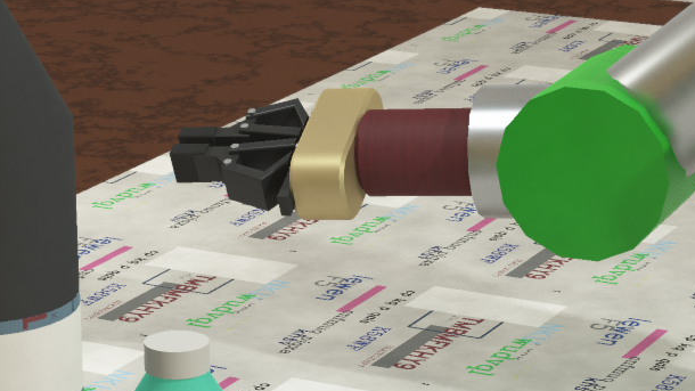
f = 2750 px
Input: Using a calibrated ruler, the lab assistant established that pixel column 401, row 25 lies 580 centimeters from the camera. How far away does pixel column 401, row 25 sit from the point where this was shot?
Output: 580 centimeters
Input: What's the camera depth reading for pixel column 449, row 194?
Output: 150.8 centimeters
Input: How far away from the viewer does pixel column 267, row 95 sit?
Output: 523.8 centimeters
